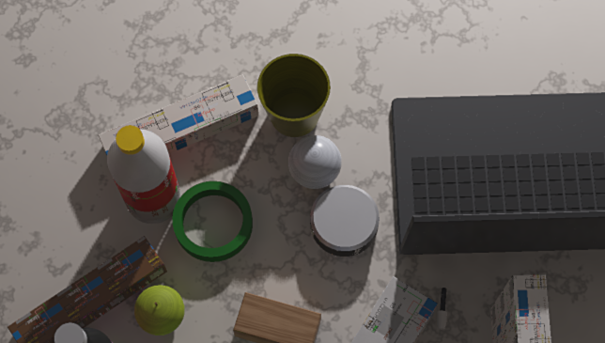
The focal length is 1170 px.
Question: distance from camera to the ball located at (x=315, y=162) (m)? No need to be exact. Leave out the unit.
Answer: 1.4

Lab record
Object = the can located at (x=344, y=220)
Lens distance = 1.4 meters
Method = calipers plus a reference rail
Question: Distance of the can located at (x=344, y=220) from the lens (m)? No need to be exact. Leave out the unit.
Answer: 1.4

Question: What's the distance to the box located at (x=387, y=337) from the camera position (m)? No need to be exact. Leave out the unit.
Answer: 1.3

